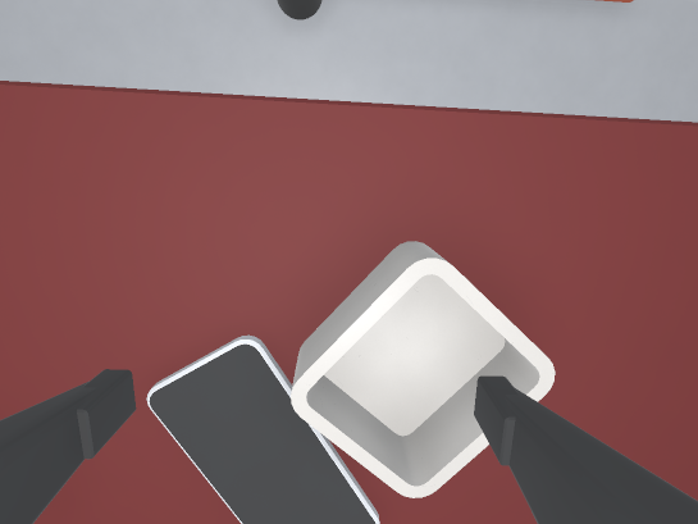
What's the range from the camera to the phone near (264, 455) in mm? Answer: 216
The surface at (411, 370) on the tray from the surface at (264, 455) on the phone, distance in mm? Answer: 92
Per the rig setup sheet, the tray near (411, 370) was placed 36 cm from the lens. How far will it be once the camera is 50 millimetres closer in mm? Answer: 310
